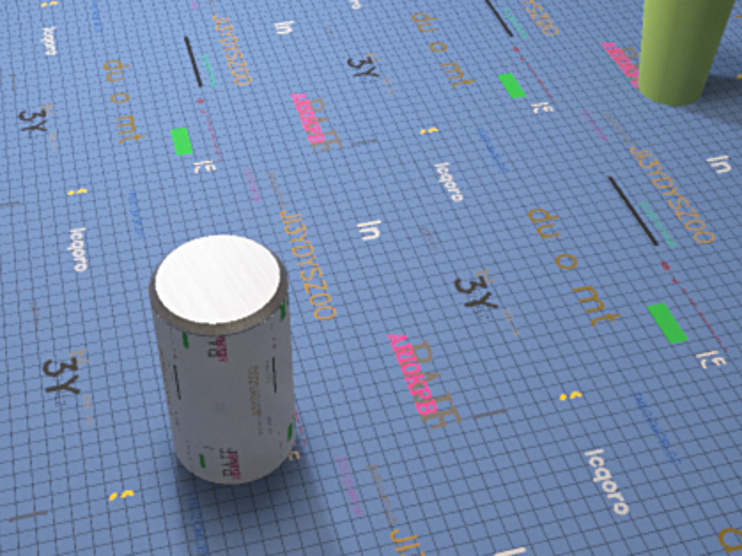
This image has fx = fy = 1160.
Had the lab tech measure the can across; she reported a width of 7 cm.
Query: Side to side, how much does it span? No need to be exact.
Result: 7 cm
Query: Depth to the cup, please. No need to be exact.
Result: 88 cm
